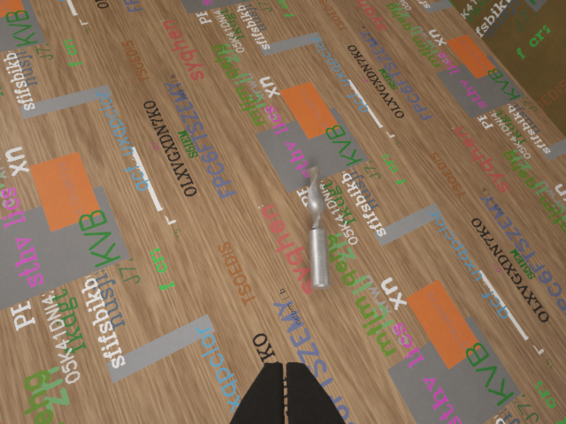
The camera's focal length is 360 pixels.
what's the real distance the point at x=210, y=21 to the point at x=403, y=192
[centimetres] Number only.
21.7

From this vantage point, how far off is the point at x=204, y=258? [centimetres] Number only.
23

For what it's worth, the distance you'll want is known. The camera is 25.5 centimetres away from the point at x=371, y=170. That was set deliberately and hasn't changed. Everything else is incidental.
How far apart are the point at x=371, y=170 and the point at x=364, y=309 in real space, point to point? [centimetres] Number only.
9.7

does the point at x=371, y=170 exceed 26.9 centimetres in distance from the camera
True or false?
false

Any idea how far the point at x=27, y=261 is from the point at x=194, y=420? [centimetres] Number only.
12.2

